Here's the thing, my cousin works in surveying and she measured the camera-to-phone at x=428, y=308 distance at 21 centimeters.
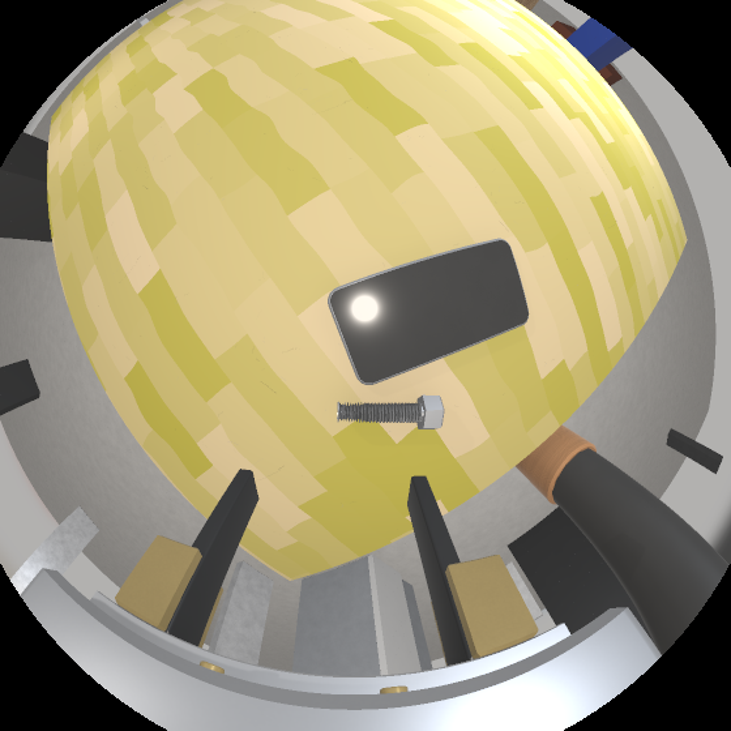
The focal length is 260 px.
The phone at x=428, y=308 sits 21 centimeters from the camera.
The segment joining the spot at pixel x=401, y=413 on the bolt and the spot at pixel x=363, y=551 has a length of 22 centimeters.
